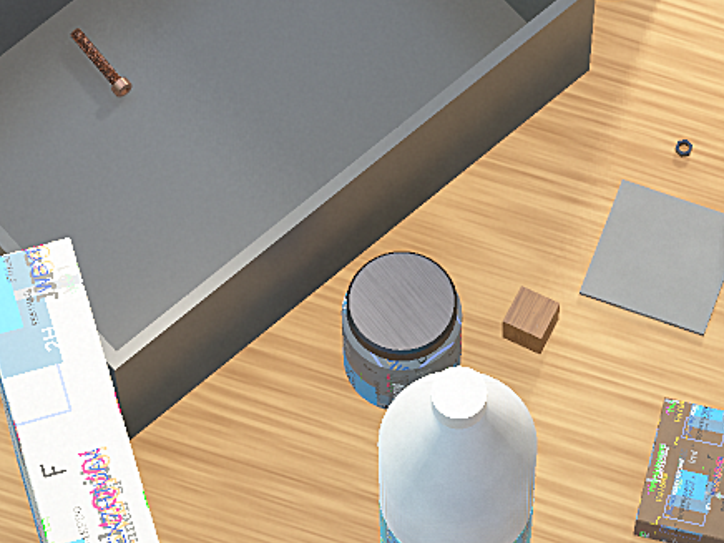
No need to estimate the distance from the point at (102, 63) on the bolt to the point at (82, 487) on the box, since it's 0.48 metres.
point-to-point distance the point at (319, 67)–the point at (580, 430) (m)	0.29
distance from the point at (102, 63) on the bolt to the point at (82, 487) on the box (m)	0.48
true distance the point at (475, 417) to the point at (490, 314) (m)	0.36
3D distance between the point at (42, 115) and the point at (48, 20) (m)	0.07
